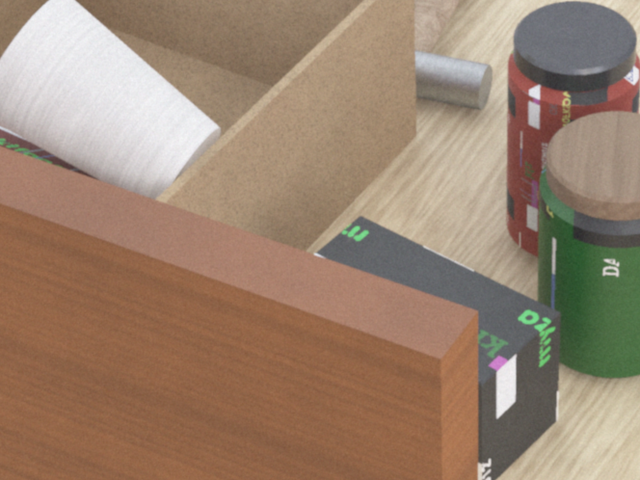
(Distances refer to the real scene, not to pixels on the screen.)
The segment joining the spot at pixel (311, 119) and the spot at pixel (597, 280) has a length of 0.2 meters.
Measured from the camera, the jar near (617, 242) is 1.4 meters away.
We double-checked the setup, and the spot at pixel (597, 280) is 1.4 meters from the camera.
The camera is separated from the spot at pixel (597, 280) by 1.4 meters.
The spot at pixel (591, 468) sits 1.4 meters from the camera.
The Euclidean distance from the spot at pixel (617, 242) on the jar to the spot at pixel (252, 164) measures 0.2 meters.
